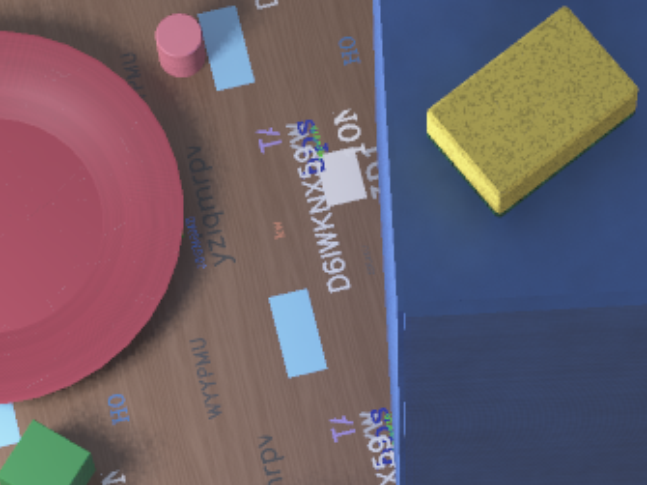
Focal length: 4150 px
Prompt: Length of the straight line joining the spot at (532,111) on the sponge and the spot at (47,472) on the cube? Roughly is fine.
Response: 2 ft.

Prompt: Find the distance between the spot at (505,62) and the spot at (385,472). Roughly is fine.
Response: 2 ft.

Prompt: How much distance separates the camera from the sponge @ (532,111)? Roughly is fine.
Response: 7 ft.

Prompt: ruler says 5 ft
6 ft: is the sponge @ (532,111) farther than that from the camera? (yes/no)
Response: No.

